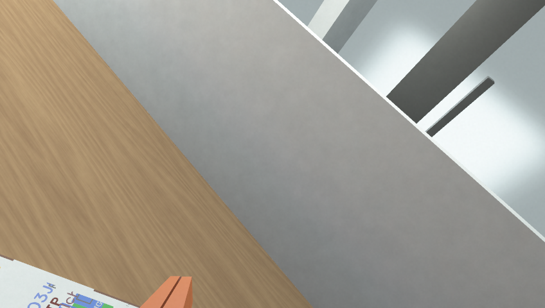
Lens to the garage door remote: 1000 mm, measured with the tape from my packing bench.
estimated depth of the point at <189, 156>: 860 mm
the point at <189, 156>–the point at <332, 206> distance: 429 mm
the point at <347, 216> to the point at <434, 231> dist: 160 mm
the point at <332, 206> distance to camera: 647 mm
